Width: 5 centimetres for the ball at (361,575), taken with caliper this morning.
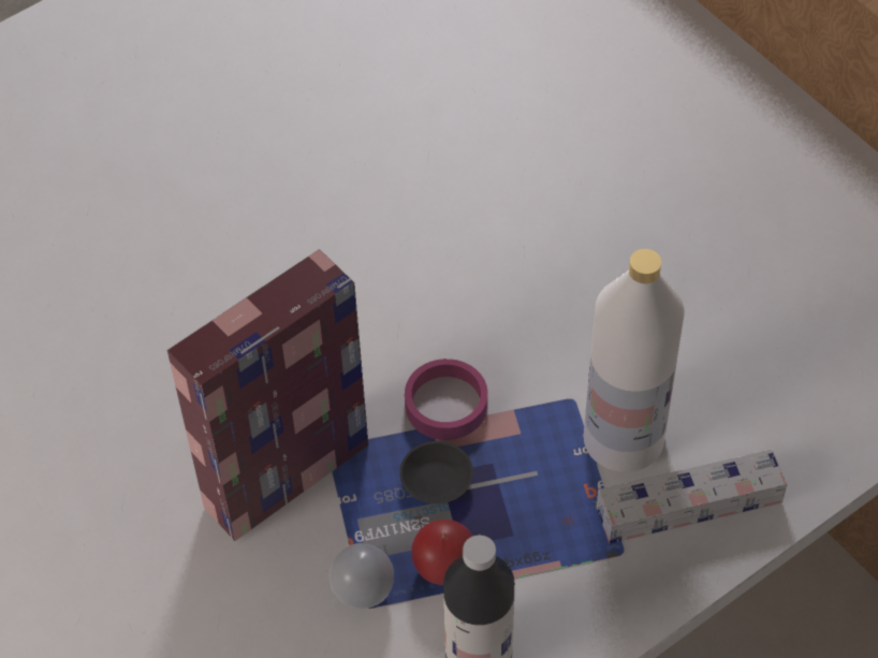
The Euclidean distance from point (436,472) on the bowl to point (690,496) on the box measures 21 centimetres.
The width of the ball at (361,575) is 5 centimetres.
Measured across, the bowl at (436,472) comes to 6 centimetres.
